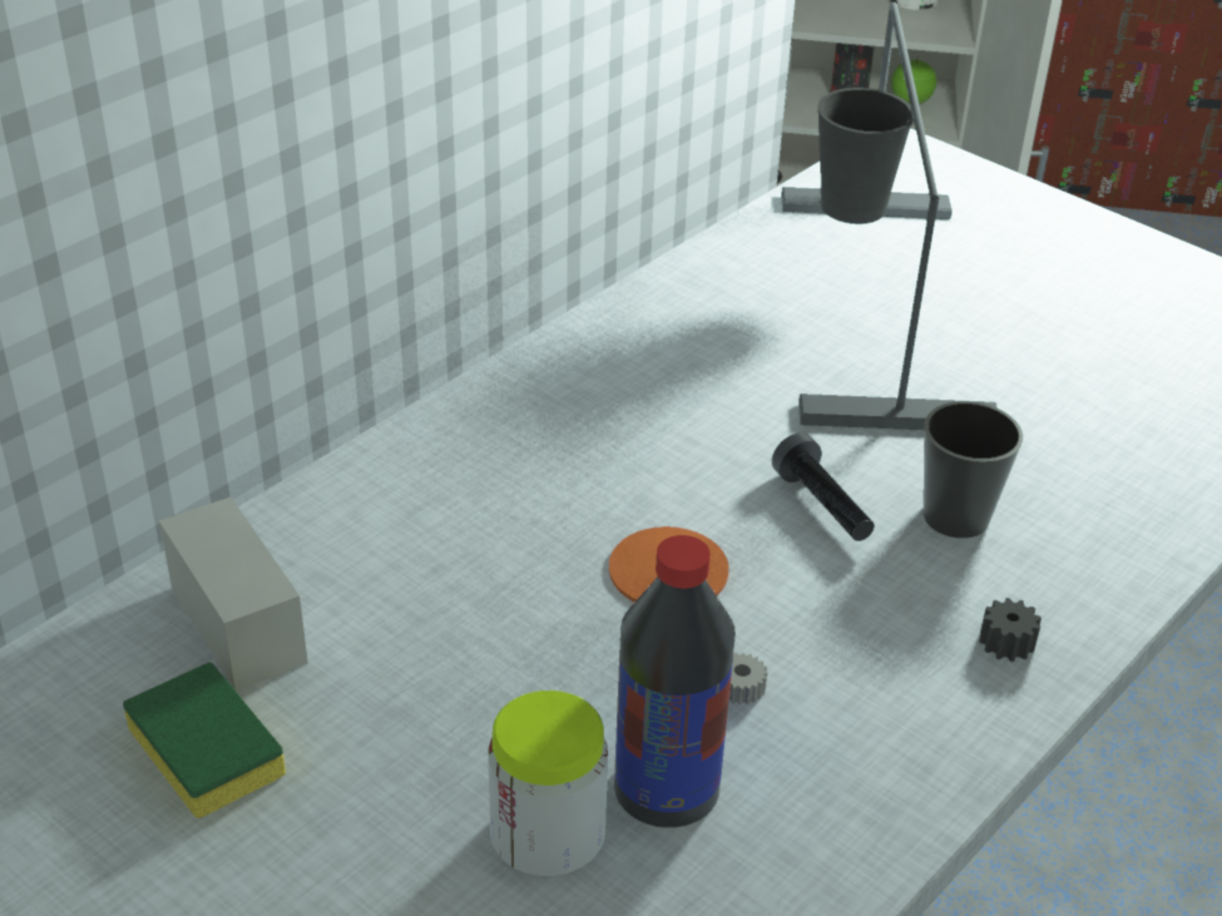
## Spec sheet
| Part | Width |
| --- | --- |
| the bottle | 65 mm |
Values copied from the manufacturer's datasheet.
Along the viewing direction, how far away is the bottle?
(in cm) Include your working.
Real span ~ 6.5 cm (from the question)
Edges: (619, 678), (730, 684)
Span in the image = sqrt((730 - 619)**2 + (684 - 678)**2) = 111 px
Focal length ~ 1750 px
Depth = focal length * real span / span in the image = 1750 * 6.5 / 111 = 102.5 cm
